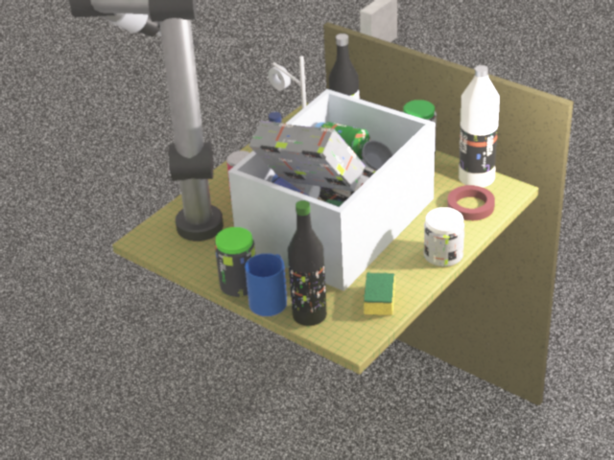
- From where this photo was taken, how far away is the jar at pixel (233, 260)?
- 2.64 metres
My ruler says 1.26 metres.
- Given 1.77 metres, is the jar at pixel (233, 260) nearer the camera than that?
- Yes
